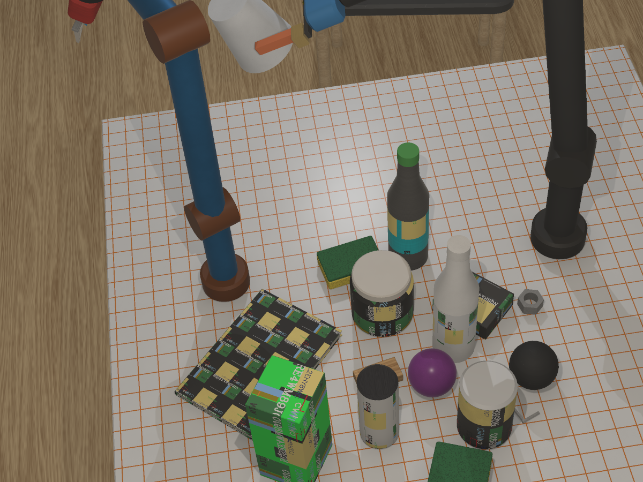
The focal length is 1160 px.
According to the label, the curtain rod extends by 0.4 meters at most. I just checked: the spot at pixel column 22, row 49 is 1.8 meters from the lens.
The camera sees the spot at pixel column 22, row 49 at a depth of 1.8 meters.
